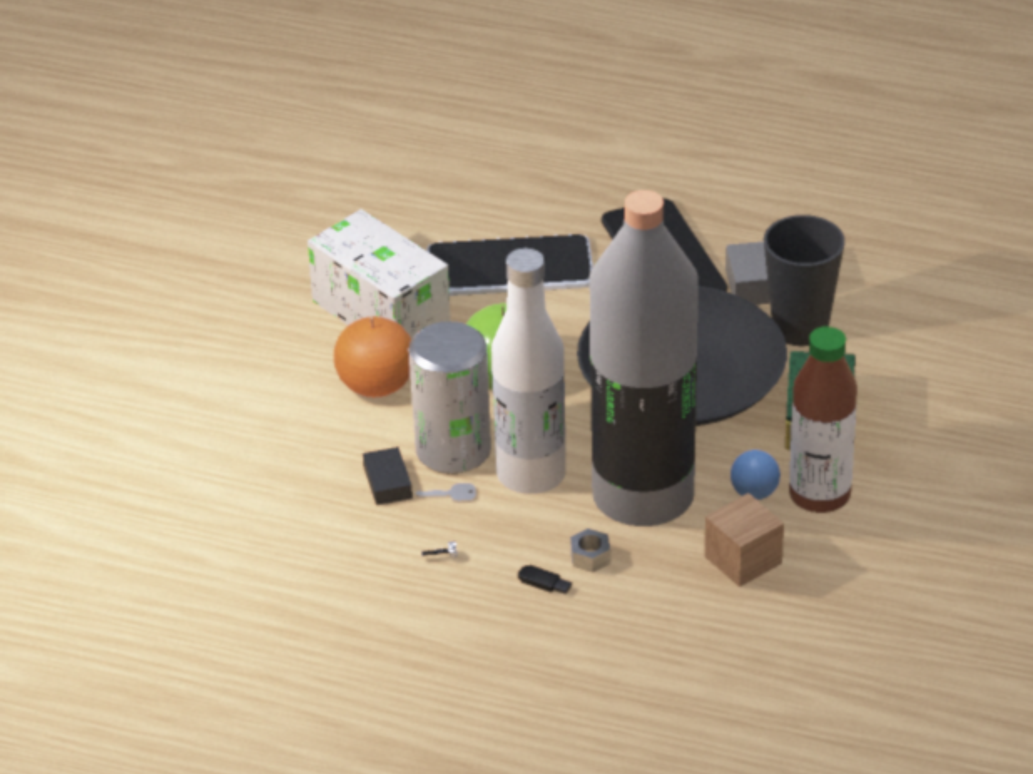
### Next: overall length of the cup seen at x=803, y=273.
0.12 m

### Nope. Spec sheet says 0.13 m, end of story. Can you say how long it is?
0.13 m

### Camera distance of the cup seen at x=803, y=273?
3.3 m

